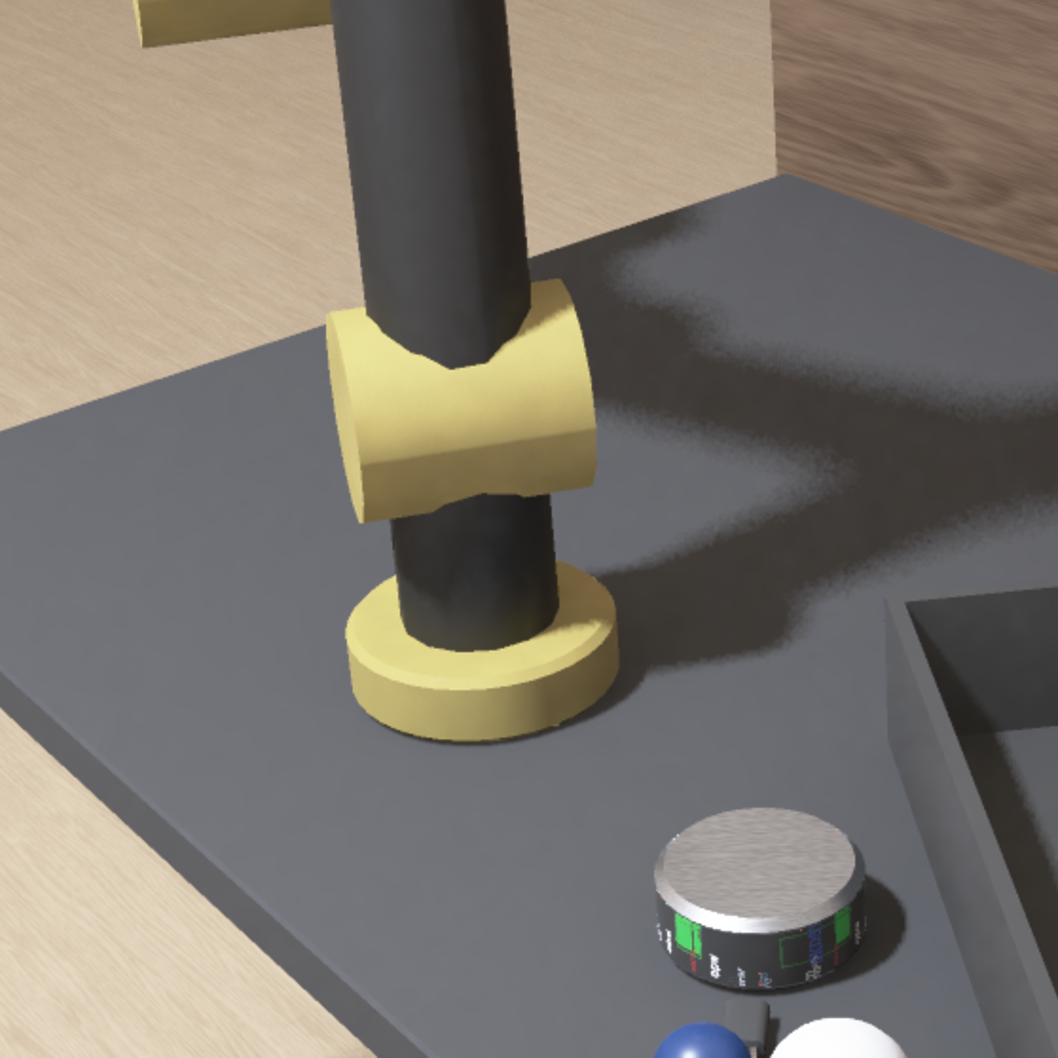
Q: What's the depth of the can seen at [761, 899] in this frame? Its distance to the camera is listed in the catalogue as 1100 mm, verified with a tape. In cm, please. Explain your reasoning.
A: Distance from the camera = 110.0 cm (your figure)
No estimate is needed, so the answer is 110.0 cm.
